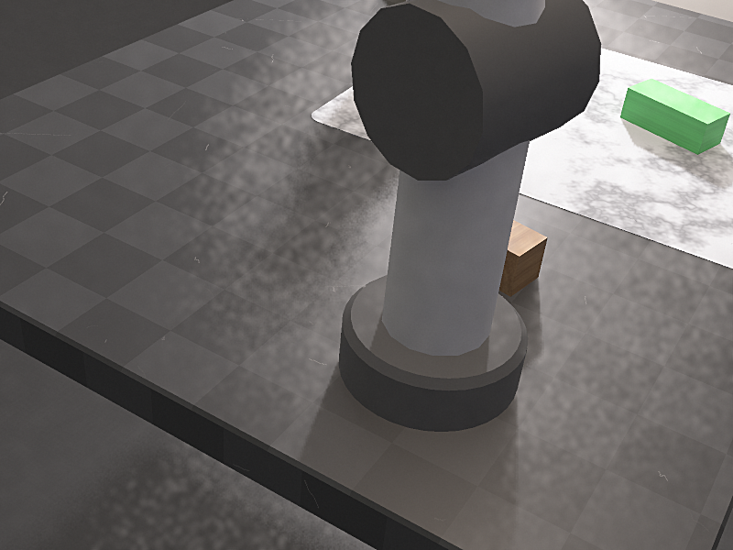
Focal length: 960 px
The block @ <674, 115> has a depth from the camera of 28.6 inches.
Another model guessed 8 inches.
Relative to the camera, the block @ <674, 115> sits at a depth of 28.6 inches.
